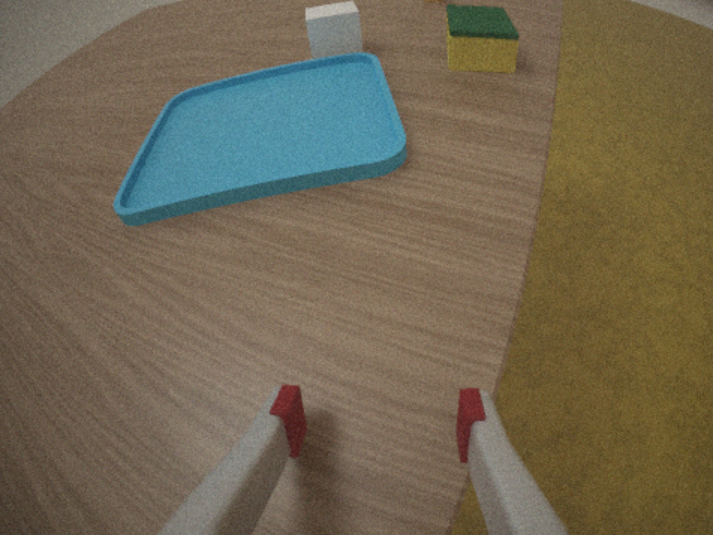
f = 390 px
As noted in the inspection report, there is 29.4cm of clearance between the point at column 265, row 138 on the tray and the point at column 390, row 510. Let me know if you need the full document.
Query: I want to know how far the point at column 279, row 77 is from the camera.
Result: 40.2cm.
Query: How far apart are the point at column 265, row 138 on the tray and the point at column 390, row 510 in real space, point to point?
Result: 29.4cm.
